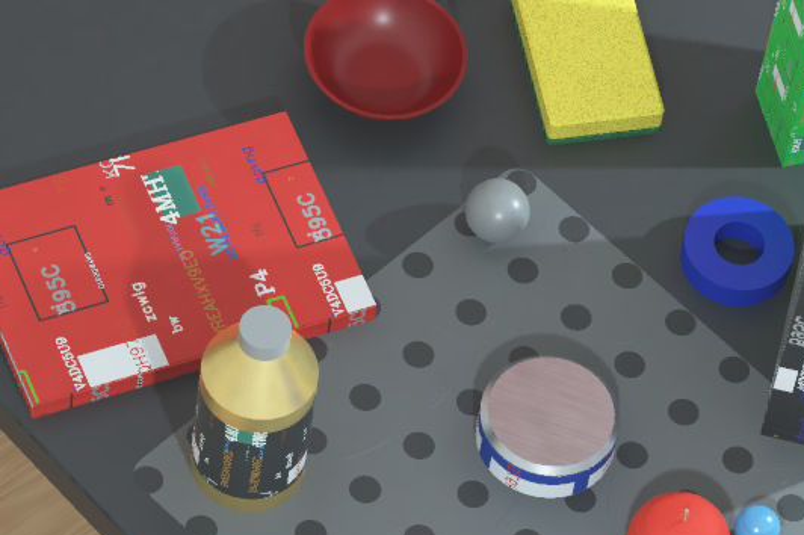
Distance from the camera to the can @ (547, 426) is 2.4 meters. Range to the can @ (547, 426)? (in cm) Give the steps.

Distance from the camera = 240.0 cm (as stated)
Answer: 240.0 cm
